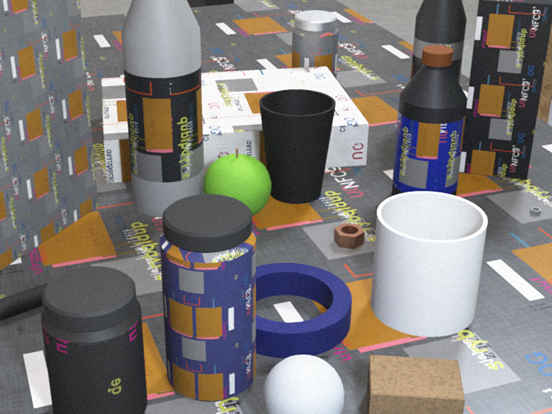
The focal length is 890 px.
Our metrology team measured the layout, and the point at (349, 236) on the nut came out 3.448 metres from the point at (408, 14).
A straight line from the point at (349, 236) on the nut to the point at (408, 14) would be 3.448 metres long.
